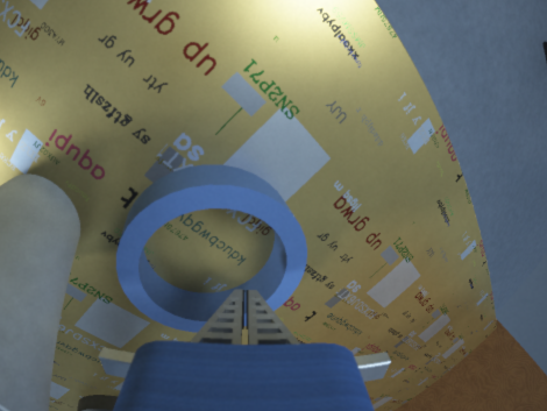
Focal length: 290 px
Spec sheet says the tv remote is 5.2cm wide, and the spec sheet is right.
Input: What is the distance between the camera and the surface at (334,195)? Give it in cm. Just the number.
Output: 17
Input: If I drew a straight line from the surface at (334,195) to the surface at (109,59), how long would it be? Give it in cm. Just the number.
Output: 13.8
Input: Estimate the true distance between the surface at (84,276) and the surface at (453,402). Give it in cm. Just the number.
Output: 66.4
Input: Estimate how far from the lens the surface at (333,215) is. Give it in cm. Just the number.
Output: 17.7
